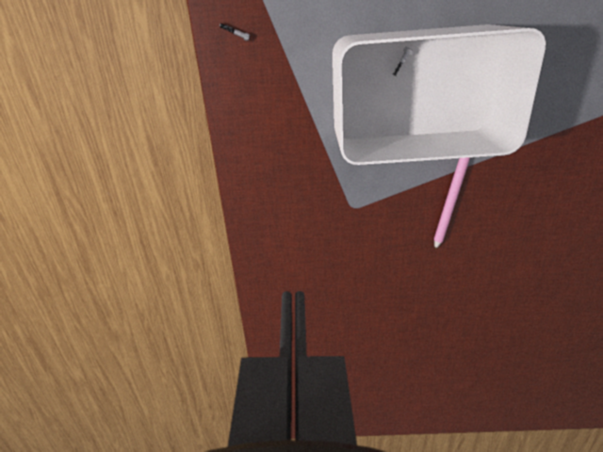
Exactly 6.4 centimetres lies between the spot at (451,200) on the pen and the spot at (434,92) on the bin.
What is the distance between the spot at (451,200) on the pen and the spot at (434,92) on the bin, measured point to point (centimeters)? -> 6.4 centimetres
